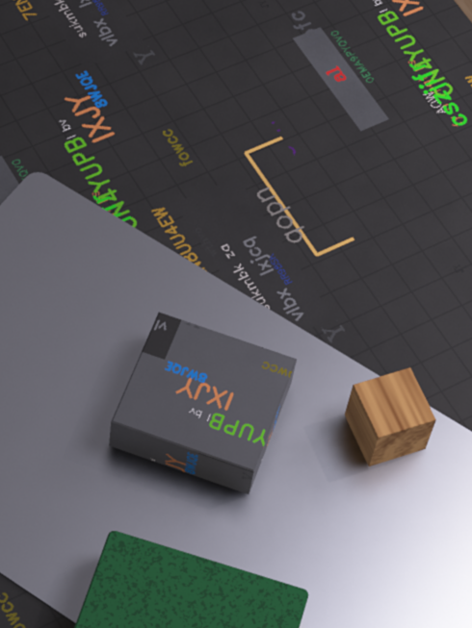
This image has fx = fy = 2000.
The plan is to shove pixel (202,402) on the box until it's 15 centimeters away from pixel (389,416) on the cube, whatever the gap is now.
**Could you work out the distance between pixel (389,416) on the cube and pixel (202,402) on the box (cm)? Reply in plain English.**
About 9.9 centimeters apart.

